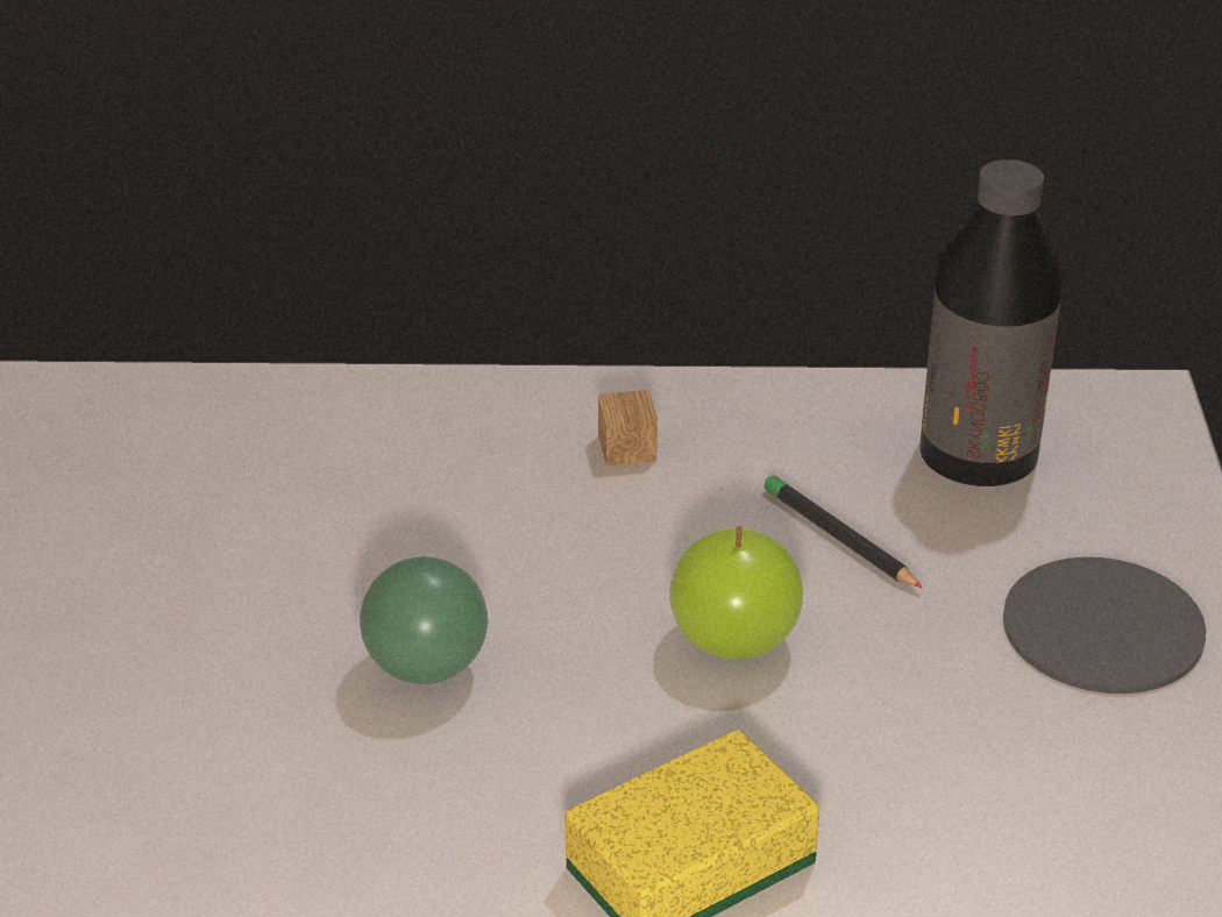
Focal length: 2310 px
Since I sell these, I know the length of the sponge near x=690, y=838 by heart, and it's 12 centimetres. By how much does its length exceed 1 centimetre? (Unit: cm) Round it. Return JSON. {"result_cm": 11}
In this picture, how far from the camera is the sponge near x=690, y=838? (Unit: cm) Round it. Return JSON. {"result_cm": 116}
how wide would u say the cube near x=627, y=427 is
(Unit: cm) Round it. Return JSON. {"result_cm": 4}
